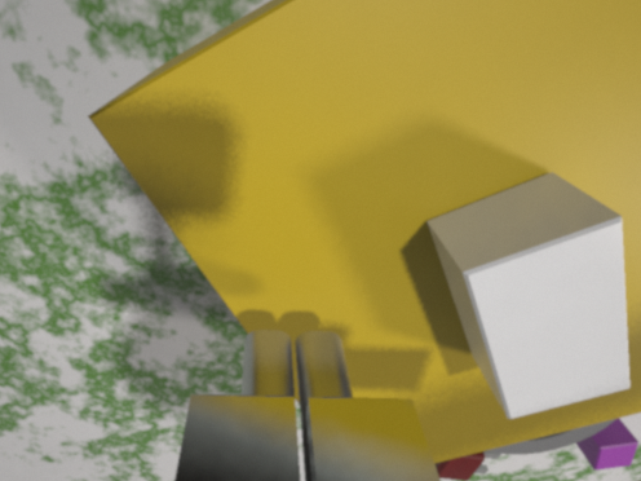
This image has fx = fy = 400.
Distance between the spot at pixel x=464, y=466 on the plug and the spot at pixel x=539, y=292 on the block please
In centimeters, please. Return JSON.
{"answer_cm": 28.4}

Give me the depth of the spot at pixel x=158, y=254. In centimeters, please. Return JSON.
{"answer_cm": 21.7}

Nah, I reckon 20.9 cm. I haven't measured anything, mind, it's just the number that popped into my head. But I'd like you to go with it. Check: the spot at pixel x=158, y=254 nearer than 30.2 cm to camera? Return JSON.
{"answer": true}

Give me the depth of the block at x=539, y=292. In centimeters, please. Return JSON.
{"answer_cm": 10.3}

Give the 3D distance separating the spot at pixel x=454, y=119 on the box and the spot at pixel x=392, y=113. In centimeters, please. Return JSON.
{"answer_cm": 1.6}

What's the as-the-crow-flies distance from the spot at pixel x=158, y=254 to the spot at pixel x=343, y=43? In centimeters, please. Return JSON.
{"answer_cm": 16.8}

